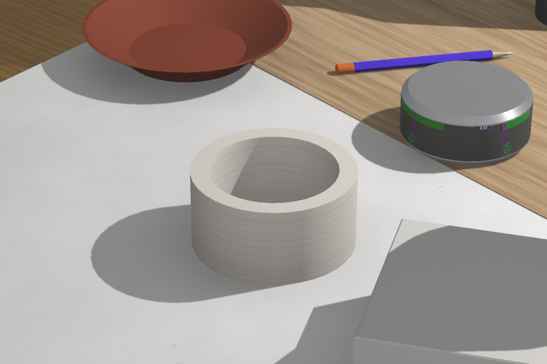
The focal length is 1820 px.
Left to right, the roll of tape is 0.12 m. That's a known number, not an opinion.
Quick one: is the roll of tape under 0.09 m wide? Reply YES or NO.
NO
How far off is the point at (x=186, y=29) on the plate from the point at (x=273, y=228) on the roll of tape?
about 0.416 m
